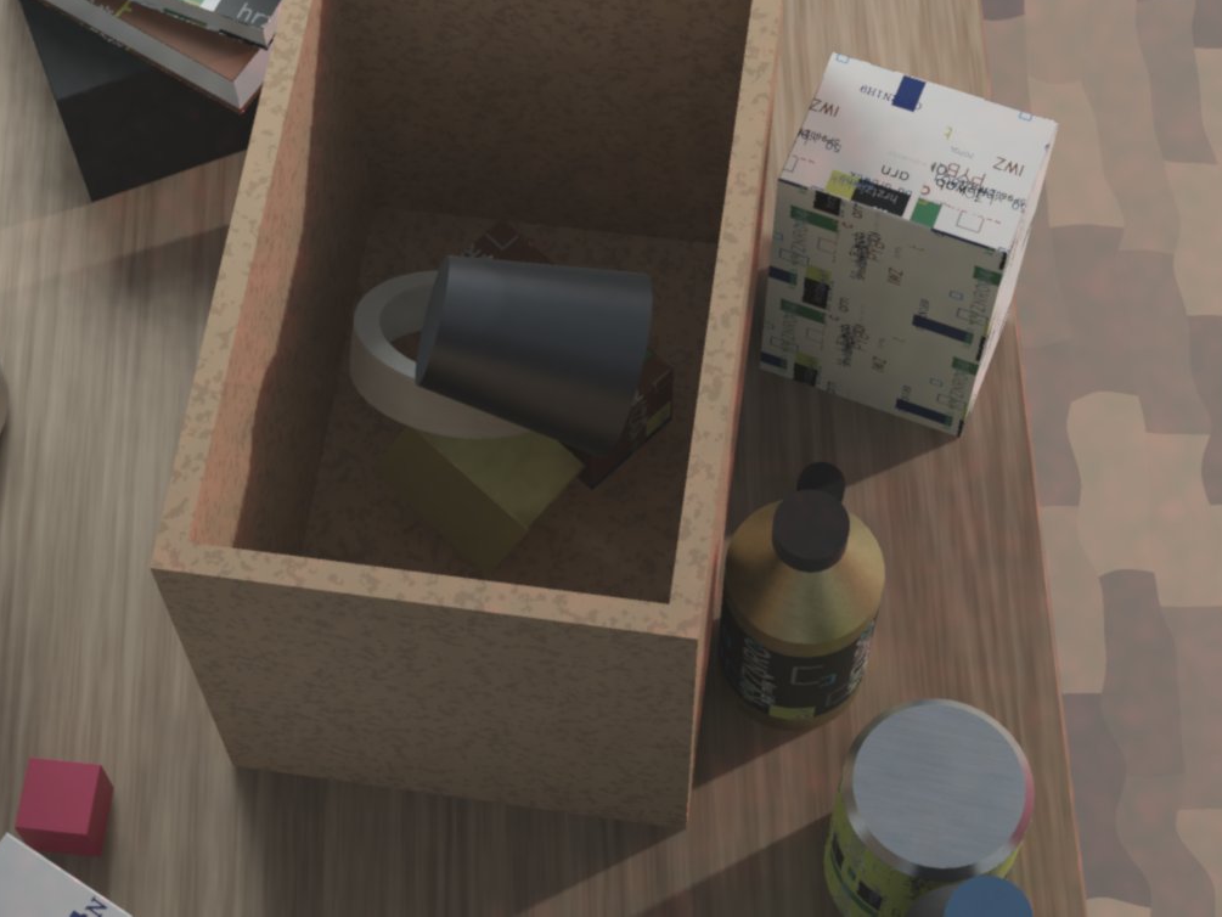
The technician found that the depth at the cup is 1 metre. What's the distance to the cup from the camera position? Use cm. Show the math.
Distance ≈ 100.0 cm (your figure)
No estimate is needed, so the answer is 100.0 cm.
